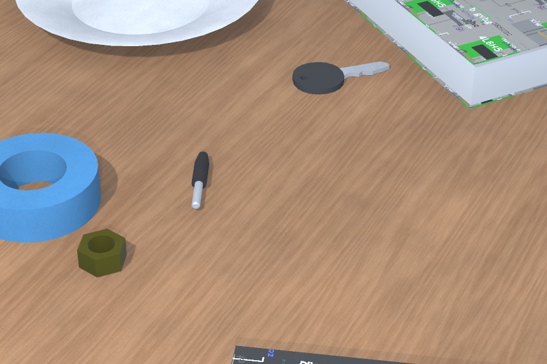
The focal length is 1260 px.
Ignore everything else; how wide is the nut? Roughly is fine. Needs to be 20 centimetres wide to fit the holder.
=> Just about 2 centimetres.
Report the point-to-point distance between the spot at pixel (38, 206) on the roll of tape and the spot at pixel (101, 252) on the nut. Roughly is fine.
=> Around 4 centimetres, point to point.
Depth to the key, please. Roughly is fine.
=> Close to 69 centimetres.
